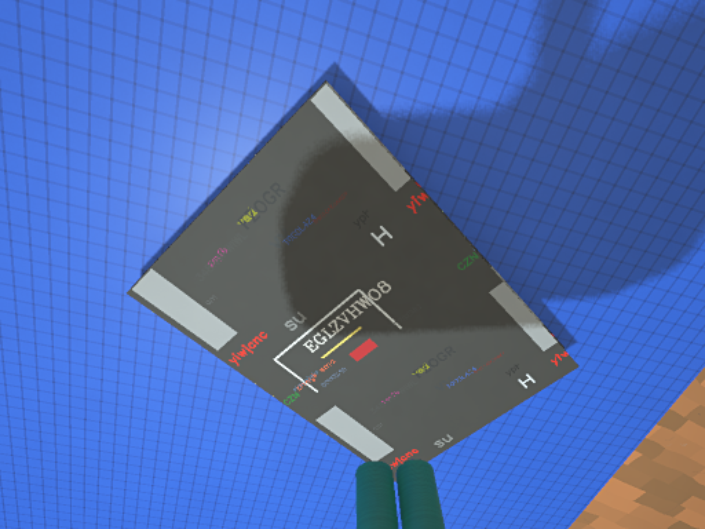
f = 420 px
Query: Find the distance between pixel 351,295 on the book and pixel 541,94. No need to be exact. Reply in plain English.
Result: approx 0.11 m
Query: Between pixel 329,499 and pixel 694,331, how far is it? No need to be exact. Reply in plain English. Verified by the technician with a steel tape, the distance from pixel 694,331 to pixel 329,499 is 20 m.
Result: Roughly 0.24 m. The 20 m figure must have the wrong number or unit.
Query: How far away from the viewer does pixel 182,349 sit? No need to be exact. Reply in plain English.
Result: Pixel 182,349 sits about 0.22 m away.
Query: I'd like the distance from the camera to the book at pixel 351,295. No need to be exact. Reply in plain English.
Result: It's 0.19 m away.
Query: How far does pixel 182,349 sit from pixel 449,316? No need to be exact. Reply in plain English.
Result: Estimated: 0.14 m.
